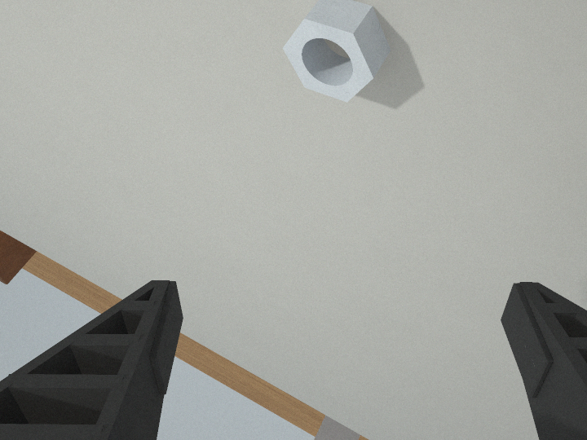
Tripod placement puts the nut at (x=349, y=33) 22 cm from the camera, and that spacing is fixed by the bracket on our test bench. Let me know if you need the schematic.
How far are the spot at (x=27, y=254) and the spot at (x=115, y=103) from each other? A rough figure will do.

242 cm

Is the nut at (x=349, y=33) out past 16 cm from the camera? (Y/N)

Y

